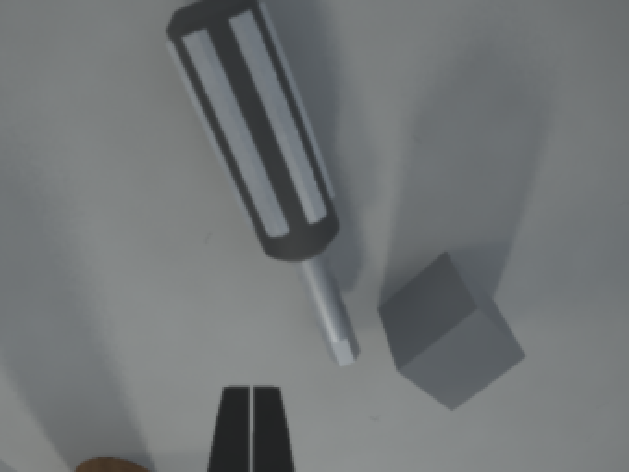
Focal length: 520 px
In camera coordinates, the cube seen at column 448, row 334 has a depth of 12.1cm.
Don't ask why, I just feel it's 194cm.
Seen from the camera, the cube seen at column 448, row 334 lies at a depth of 12.1cm.
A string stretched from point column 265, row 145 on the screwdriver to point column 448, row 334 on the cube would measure 6.2cm.
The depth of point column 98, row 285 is 13.4cm.
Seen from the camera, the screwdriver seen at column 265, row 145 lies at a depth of 9.9cm.
